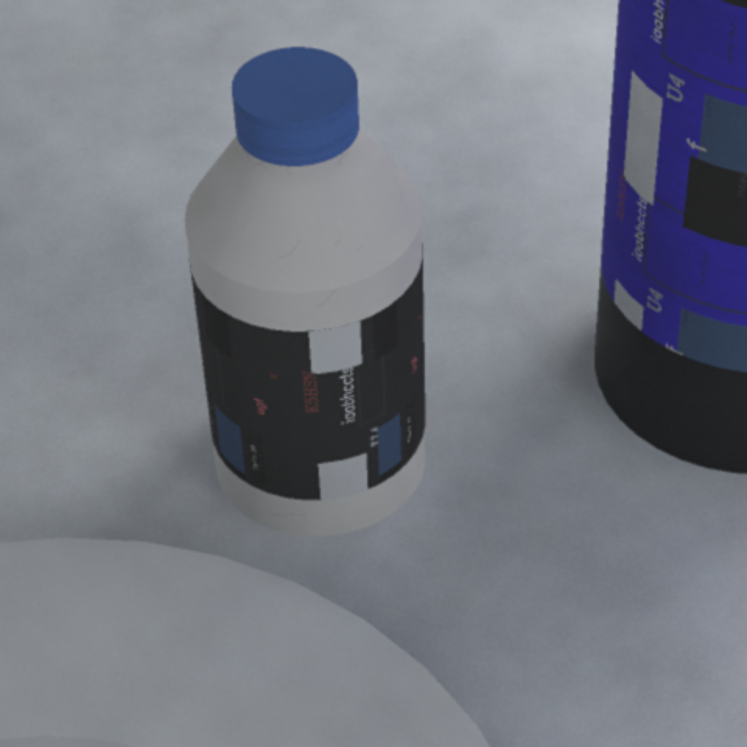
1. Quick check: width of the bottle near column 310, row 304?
The bottle near column 310, row 304 has a width of 5.7 cm.
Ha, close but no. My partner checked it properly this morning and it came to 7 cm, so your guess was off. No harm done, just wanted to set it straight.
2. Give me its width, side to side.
Width-wise, the bottle near column 310, row 304 comes in at 7 cm.
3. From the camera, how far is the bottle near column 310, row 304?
Measured from the camera, the bottle near column 310, row 304 is 58.6 cm away.
